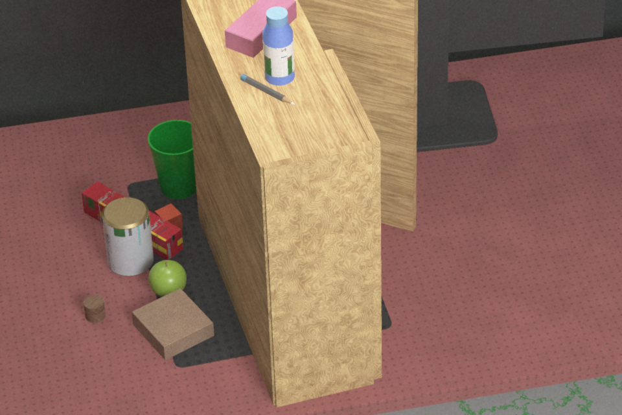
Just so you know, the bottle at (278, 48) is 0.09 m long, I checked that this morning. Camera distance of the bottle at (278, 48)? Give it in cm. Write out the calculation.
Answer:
Physical size: about 9.0 cm (as stated)
Edge pixels: (276, 6), (280, 85)
Size in pixels = sqrt((280 - 276)^2 + (85 - 6)^2) = 79 px
Focal length: about 2160 px
Distance = focal length * physical size / size in pixels = 2160 * 9.0 / 79 = 246.1 cm
